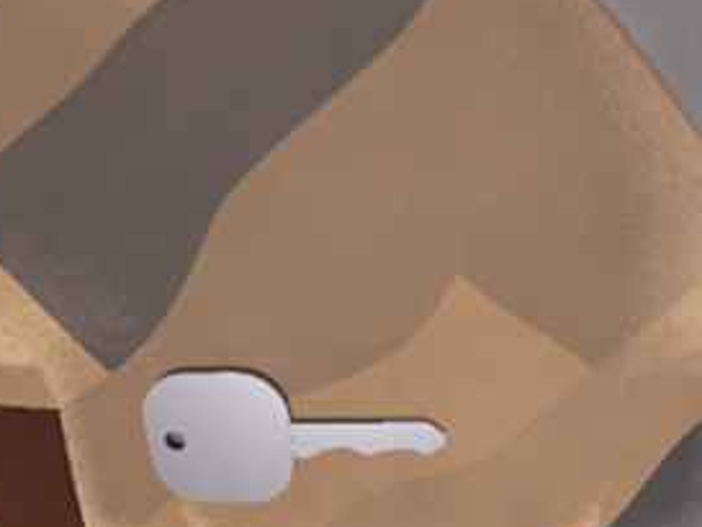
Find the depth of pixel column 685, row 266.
about 0.101 m
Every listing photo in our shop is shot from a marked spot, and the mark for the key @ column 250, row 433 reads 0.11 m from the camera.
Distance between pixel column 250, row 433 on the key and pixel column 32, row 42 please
about 0.076 m
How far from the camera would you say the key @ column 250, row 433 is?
0.11 m
